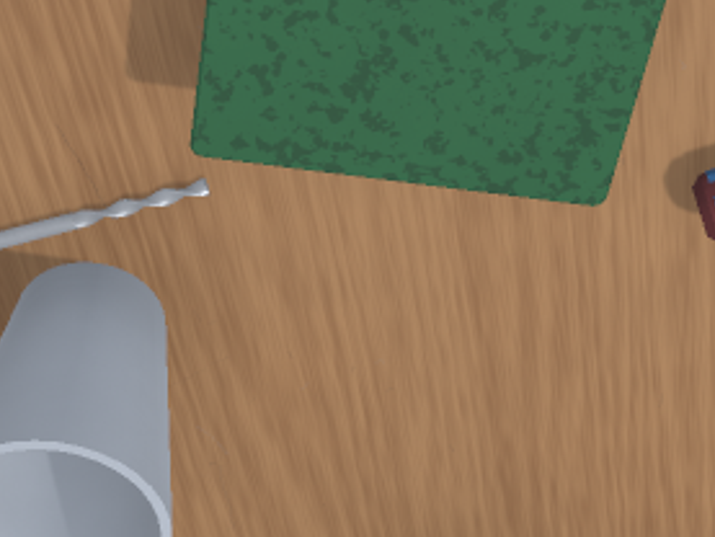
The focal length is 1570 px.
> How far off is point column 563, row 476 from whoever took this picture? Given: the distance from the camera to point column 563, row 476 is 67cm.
67cm
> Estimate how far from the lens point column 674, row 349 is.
62.8cm
